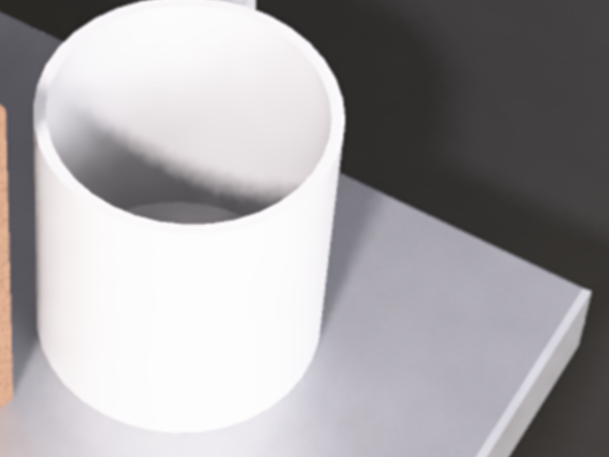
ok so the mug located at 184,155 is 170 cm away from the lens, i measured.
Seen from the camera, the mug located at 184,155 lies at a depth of 170 cm.
